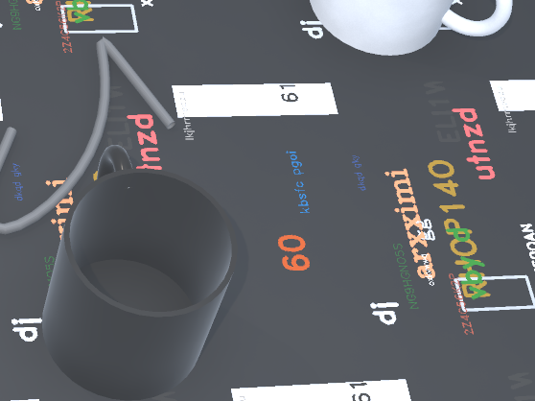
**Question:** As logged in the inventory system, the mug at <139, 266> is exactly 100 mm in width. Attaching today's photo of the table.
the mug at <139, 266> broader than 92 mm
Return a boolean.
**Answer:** True

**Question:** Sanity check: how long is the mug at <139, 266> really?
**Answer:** 144 mm

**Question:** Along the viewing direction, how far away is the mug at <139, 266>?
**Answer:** 1120 mm

